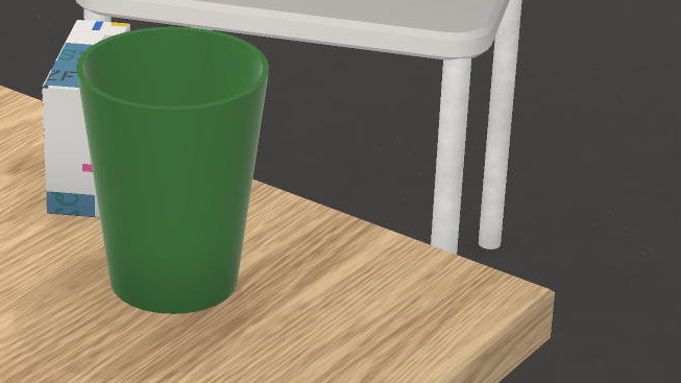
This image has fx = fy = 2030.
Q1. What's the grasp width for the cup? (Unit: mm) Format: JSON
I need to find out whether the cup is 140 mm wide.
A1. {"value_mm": 75}

